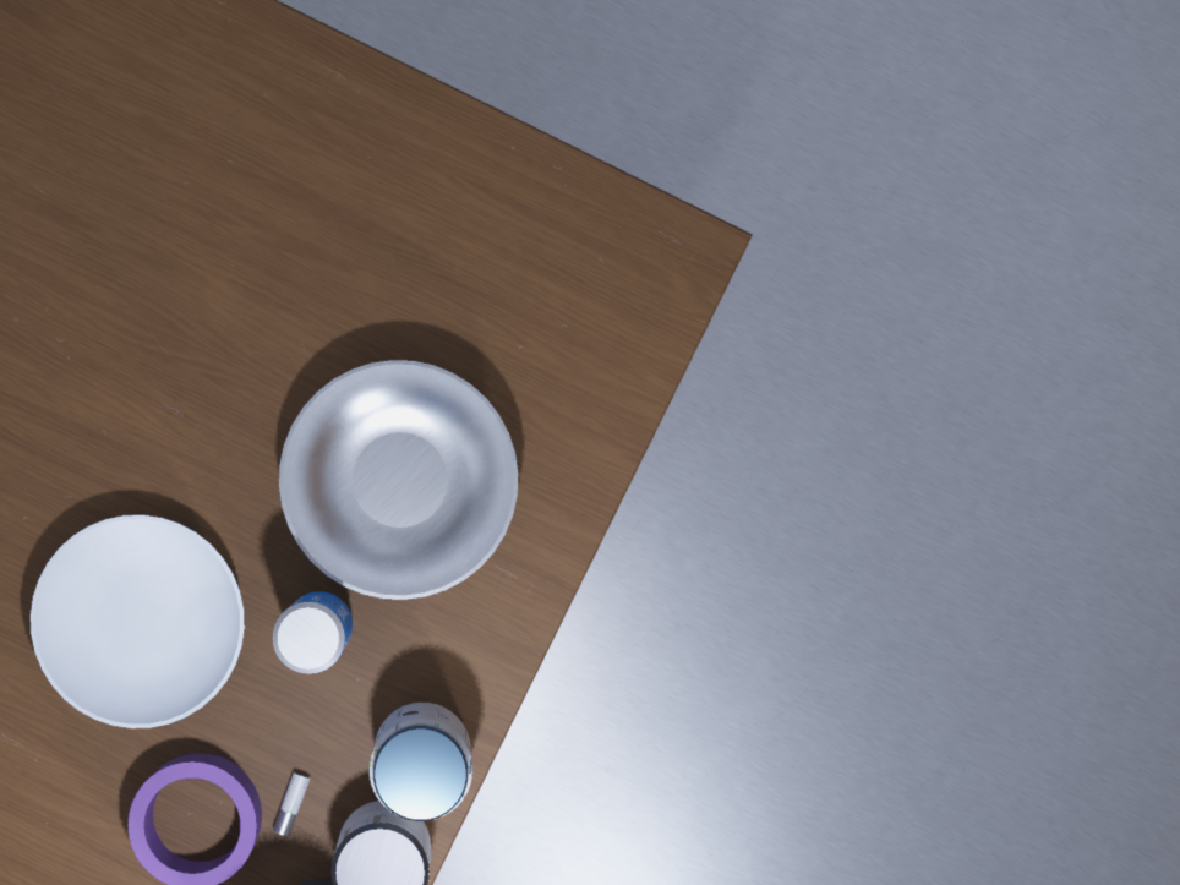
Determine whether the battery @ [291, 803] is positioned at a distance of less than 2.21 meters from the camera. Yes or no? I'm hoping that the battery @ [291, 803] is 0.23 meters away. yes
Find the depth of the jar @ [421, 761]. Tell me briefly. That's 1.43 meters.
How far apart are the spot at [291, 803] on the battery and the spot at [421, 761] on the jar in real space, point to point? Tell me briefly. About 0.16 meters apart.
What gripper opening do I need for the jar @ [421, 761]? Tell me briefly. About 0.08 meters across.
